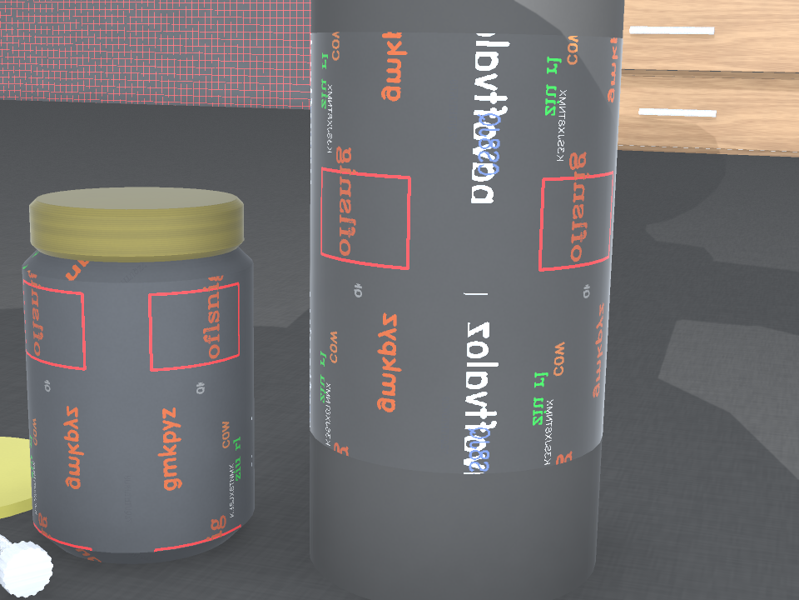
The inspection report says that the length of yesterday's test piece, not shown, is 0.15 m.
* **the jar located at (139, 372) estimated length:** 0.115 m.
